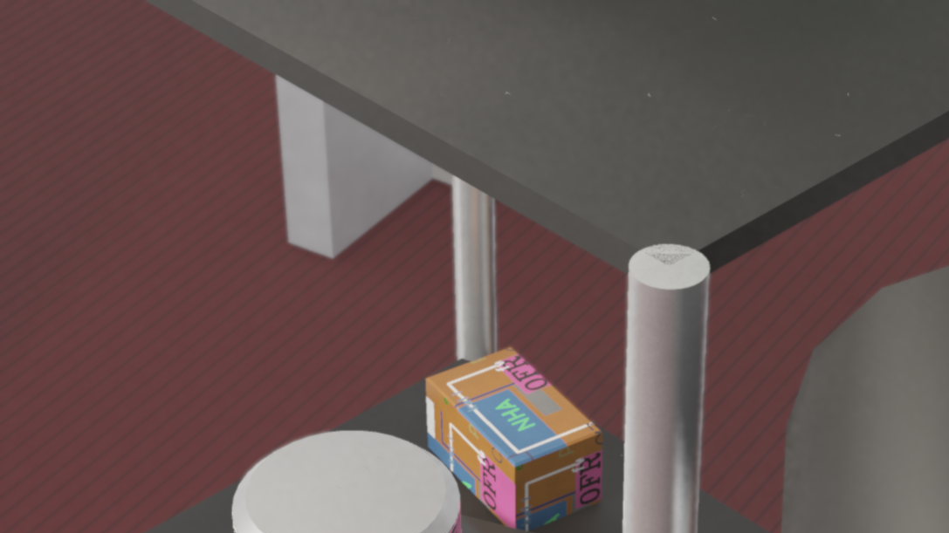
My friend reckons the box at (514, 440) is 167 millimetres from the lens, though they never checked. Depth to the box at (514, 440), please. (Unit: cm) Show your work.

True size ≈ 4.8 cm
Endpoints: (467, 485), (561, 394)
Size in the image = √((561 − 467)² + (485 − 394)²) = 131 px
Focal length ≈ 2450 px
Depth = focal length × true size ÷ size in the image = 2450 × 4.8 ÷ 131 = 89.8 cm
